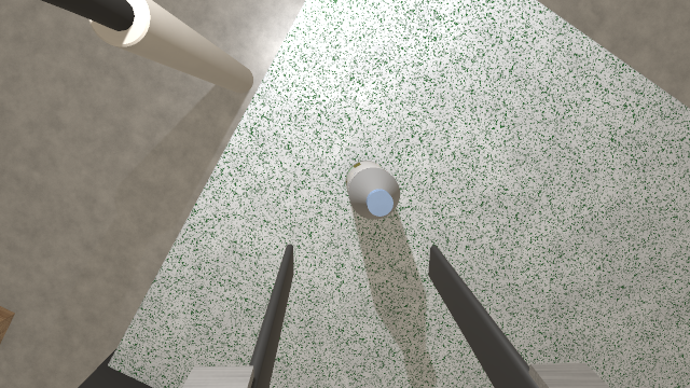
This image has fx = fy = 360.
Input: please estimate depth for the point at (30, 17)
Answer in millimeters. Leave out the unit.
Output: 1170
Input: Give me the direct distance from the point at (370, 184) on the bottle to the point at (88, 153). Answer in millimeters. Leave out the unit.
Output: 1226
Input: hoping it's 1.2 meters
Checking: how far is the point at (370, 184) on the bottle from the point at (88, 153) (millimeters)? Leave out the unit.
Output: 1226
